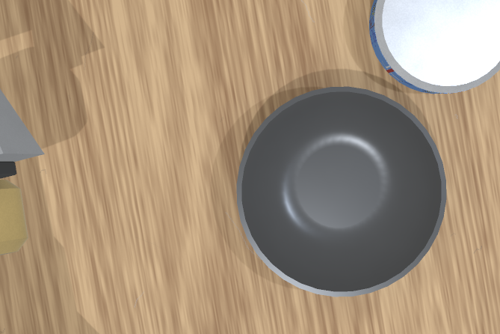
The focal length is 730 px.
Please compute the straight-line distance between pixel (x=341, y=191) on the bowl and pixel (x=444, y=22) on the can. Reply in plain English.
Straight-line distance, pixel (x=341, y=191) on the bowl to pixel (x=444, y=22) on the can: 12.1cm.
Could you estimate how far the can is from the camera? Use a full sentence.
The camera sees the can at a depth of 42.4cm.
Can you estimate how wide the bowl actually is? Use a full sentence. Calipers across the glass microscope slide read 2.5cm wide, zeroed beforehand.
The width across the bowl works out to 12.3cm.
